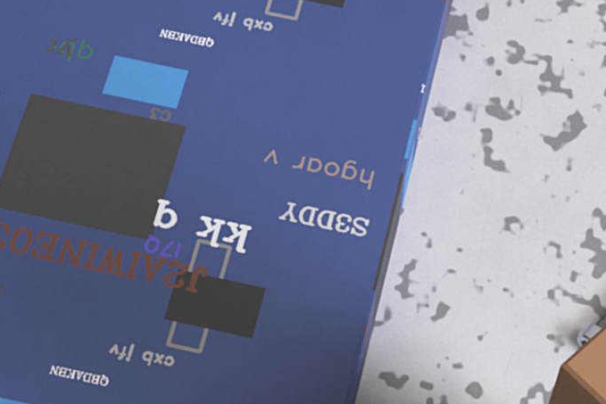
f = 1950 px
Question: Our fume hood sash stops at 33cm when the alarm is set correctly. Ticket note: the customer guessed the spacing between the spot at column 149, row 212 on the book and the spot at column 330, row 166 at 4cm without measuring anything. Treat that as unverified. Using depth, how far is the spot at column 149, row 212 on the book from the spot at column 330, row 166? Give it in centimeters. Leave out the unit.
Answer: 6

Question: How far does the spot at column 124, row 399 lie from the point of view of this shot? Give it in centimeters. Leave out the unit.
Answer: 54

